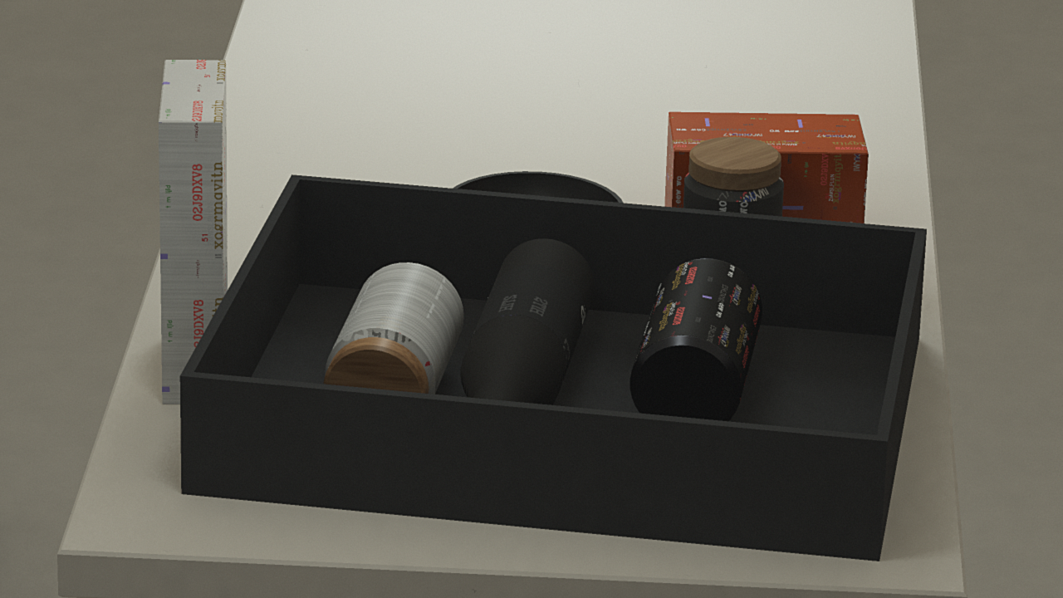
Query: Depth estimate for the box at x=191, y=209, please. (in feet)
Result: 8 feet
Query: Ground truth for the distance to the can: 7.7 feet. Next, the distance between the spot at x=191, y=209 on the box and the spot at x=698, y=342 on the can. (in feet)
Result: 1 foot
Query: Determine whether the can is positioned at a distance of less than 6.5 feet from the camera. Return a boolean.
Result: false
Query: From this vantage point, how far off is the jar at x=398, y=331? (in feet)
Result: 7.7 feet
